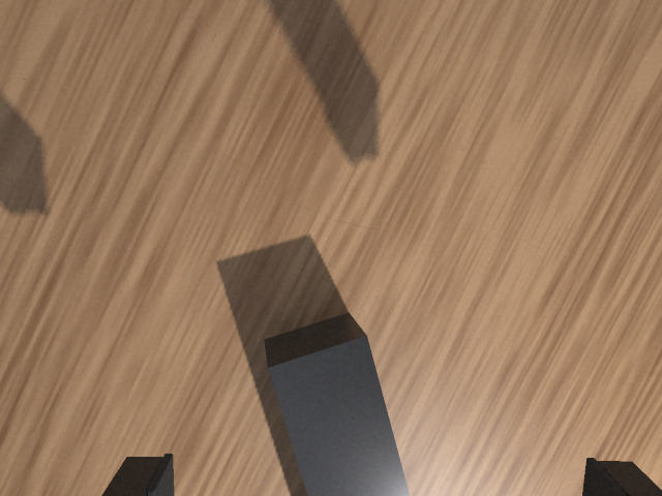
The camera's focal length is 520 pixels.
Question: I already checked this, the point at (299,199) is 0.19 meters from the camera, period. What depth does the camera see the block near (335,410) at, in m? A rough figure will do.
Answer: about 0.17 meters

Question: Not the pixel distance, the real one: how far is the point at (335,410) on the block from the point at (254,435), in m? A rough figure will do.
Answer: about 0.04 meters

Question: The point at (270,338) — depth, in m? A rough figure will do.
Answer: about 0.19 meters

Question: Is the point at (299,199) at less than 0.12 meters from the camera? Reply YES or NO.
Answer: NO

